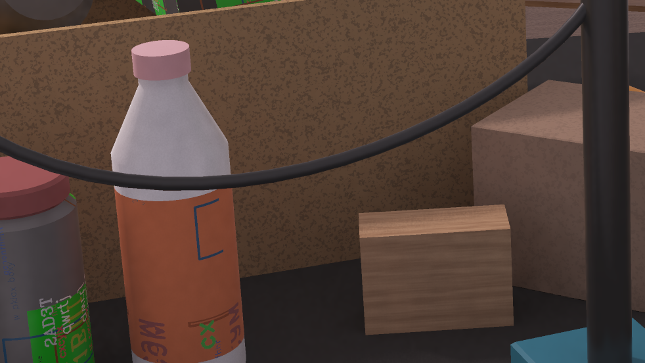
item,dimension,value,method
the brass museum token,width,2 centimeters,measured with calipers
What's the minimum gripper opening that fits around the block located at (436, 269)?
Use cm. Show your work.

Depth ≈ 99.6 cm
Edges: (362, 274), (511, 265)
Apparent size = √((511 - 362)² + (274 - 265)²) = 149 px
Focal length ≈ 1770 px
Physical size = depth × apparent size / focal length = 99.6 × 149 / 1770 = 8.4 cm
